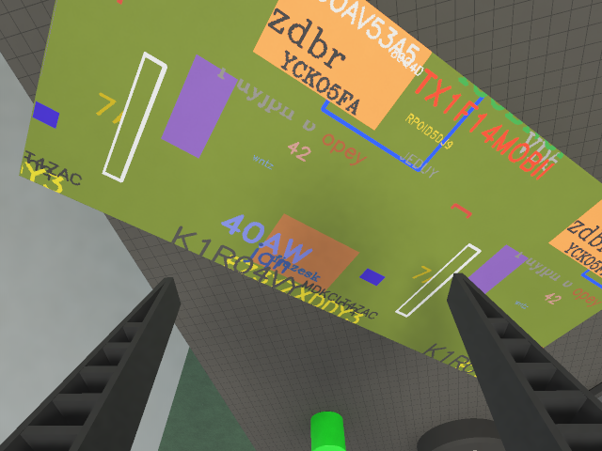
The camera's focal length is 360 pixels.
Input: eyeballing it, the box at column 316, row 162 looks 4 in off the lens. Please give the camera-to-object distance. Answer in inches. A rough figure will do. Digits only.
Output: 5
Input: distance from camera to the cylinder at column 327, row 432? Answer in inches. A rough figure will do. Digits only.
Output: 12
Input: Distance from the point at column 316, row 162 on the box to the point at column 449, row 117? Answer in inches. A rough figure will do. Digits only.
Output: 2
